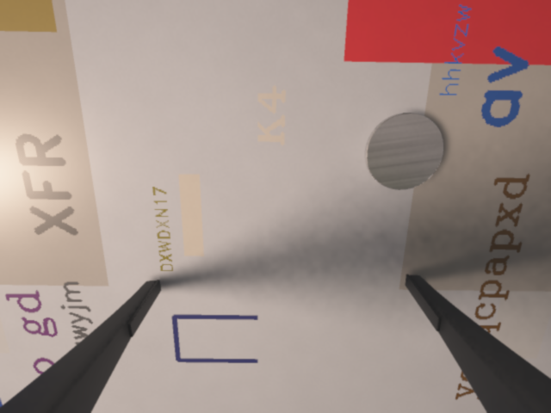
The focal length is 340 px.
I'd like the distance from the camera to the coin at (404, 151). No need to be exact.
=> 4 in
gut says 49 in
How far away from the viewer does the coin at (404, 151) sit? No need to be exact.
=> 4 in
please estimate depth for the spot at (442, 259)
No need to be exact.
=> 4 in
